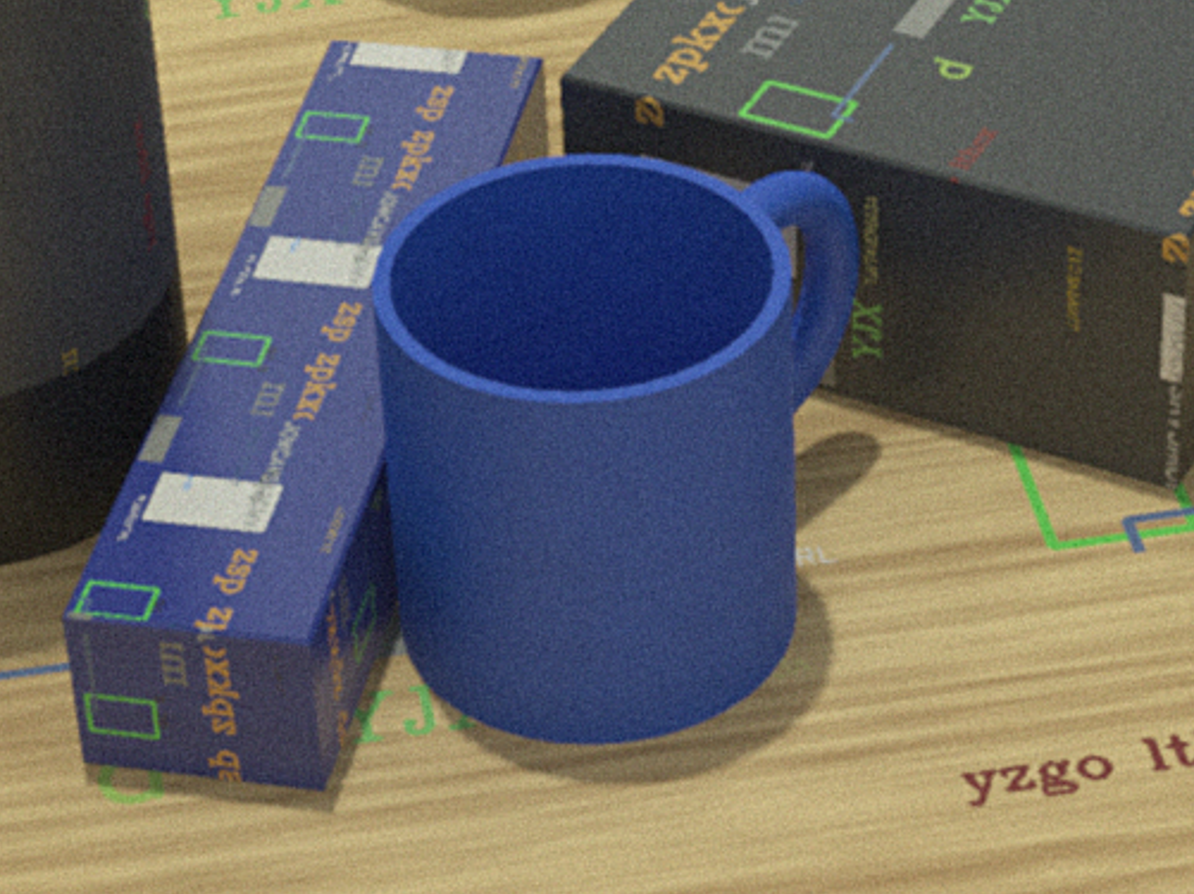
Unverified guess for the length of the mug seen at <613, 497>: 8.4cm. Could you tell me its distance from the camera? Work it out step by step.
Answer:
Physical size: about 10.6 cm
Edges: (614, 156), (614, 742)
Apparent size = 742 - 156 = 586 px
Focal length: about 4620 px
Distance from the camera = focal length * physical size / apparent size = 4620 * 10.6 / 586 = 83.6 cm
